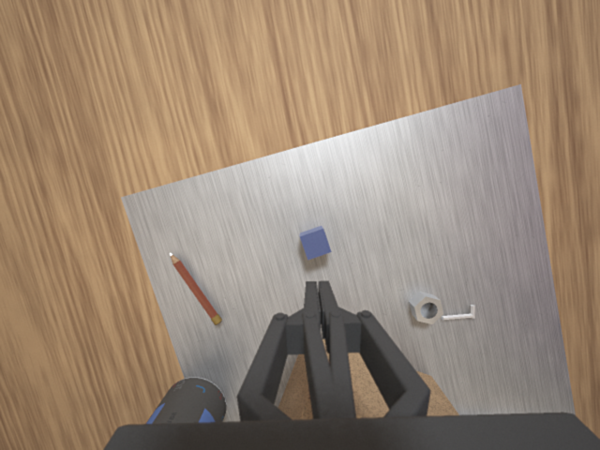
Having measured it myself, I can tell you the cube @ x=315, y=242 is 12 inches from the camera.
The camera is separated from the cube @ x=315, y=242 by 12 inches.
